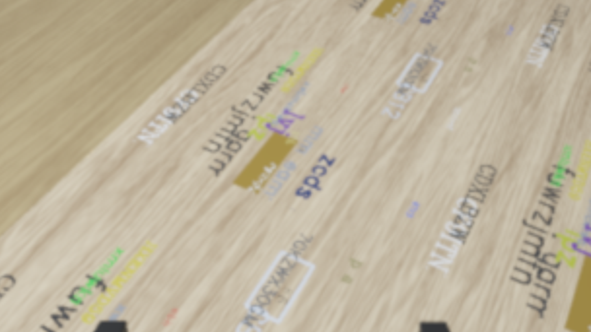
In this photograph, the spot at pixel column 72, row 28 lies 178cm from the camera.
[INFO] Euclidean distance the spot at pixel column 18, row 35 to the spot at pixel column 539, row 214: 156.9cm
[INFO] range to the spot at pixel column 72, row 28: 178cm
